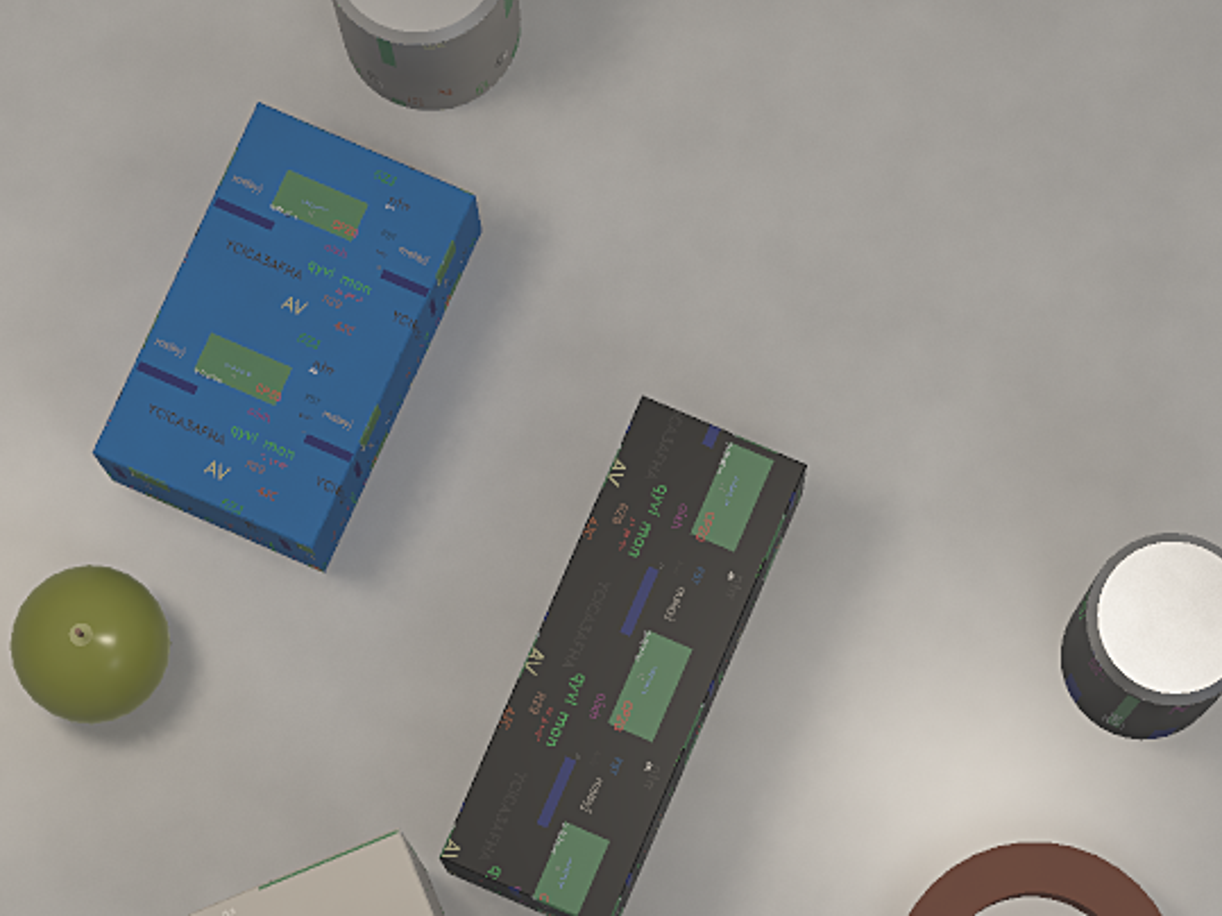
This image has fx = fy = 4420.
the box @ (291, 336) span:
0.16 meters
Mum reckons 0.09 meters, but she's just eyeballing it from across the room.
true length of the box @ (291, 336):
0.16 meters
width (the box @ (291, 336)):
0.1 meters
